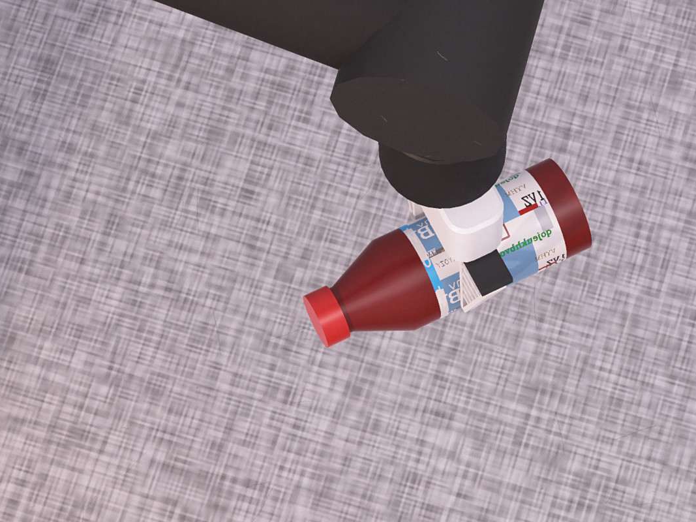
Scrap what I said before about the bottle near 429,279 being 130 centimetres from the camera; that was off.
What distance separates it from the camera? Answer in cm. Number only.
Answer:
163
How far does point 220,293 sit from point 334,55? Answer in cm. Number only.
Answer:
115
